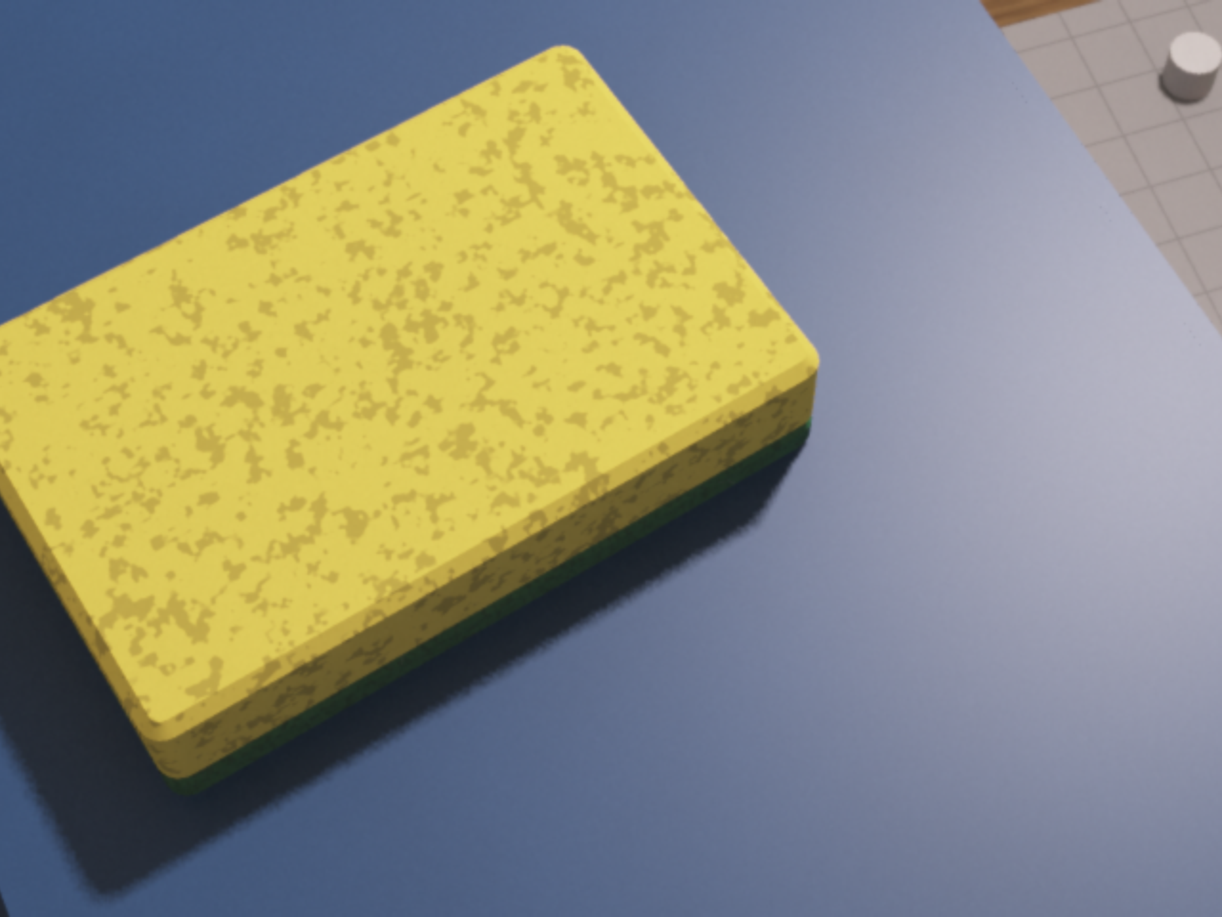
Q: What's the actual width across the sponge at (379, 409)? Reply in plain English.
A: 7.6 cm, roughly.
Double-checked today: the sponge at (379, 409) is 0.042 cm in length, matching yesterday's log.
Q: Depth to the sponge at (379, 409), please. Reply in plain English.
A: 35 cm, roughly.
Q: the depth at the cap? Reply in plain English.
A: I'd say 86.1 cm.
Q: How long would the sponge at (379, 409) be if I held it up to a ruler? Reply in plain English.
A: That 0.042 cm doesn't fit this picture. I'd estimate 11.4 cm.
